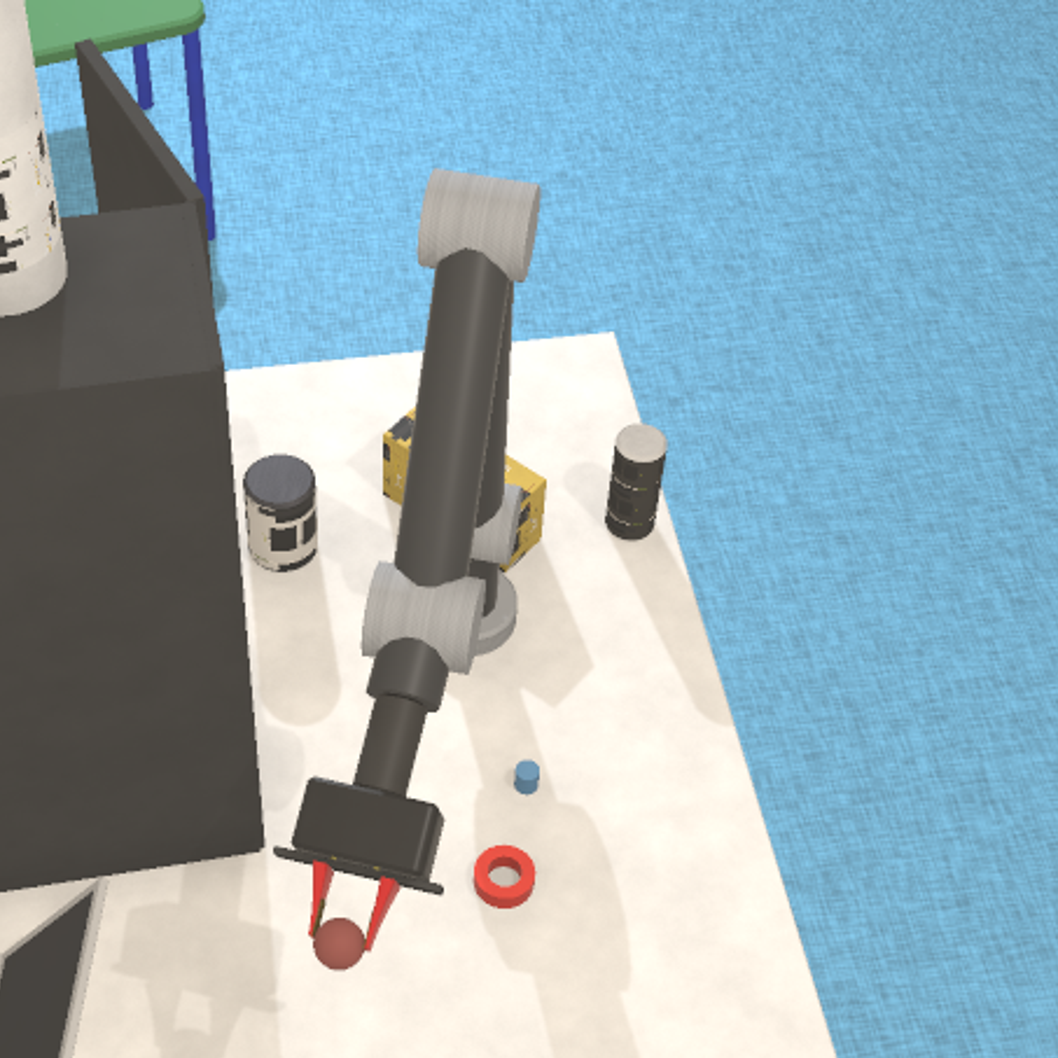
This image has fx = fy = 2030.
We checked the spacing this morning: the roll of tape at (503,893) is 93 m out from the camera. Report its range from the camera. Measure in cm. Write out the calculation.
93 m can't be right, so I'll go by the picture.
Physical size ≈ 5.4 cm
Opposite edges: (475, 876), (533, 876)
Apparent size = 533 - 475 = 58 px
Depth = focal length × physical size / apparent size = 2030 × 5.4 / 58 = 189.0 cm
